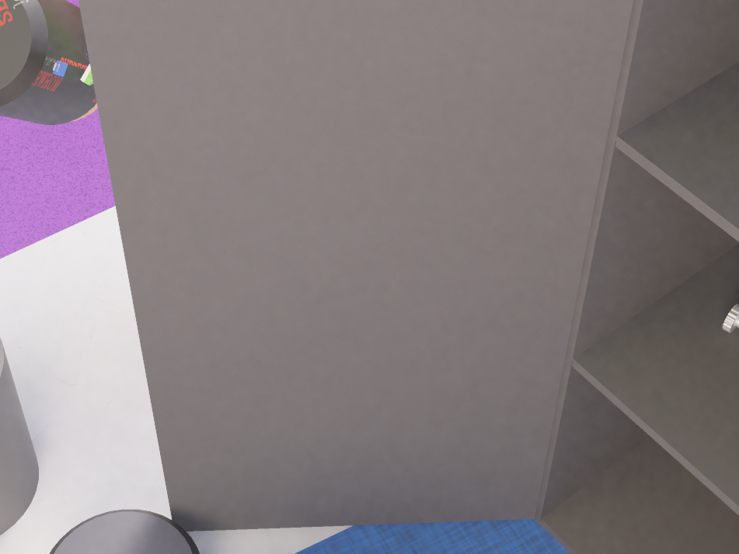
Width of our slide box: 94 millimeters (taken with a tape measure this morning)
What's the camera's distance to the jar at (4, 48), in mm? Depth: 678 millimeters.
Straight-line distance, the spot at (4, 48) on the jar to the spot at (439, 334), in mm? approx 246 millimeters
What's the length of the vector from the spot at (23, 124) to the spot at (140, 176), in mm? Estimated: 1733 millimeters.
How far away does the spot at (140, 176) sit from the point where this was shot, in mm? About 586 millimeters.
